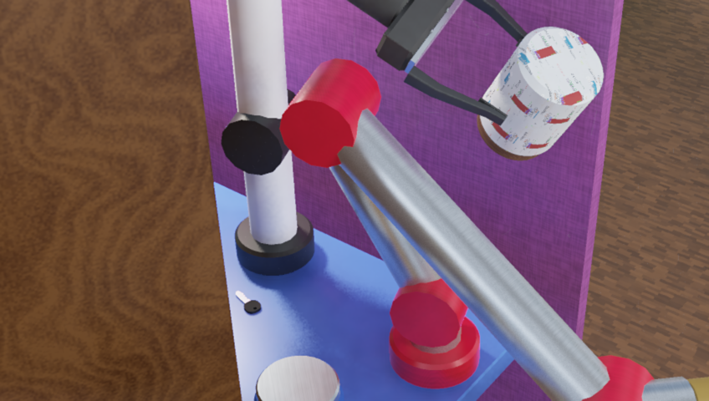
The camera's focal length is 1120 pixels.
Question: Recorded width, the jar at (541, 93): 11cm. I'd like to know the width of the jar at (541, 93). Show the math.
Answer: Actual size ~ 11.0 cm, as given
No estimate is needed, so the answer is 11.0 cm.
